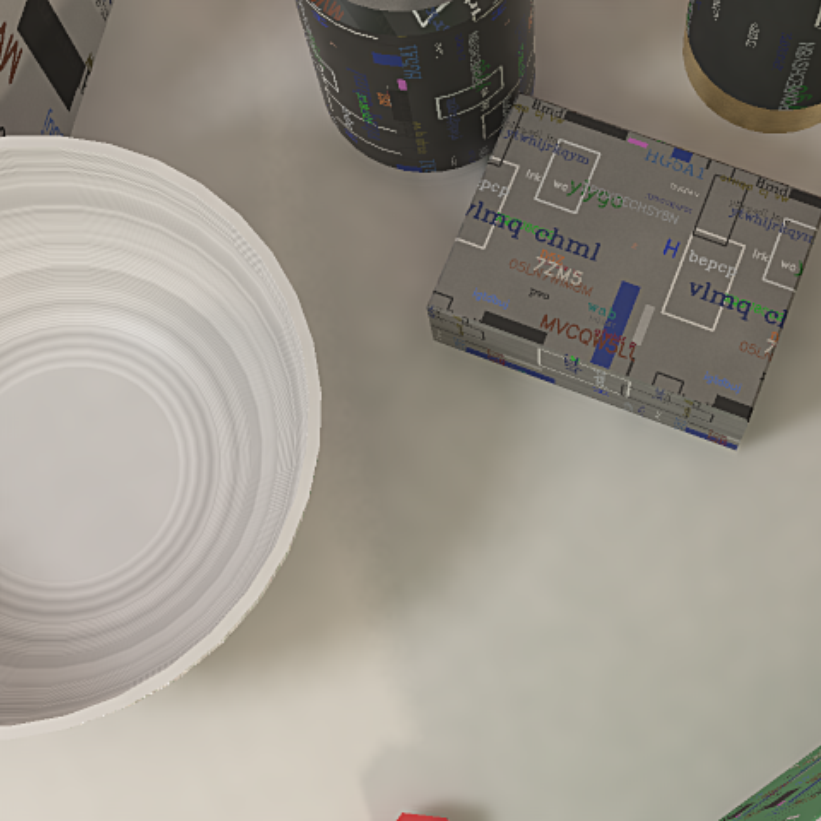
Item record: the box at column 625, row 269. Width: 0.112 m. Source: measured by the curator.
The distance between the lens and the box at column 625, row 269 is 0.542 m.
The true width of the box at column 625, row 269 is 0.112 m.
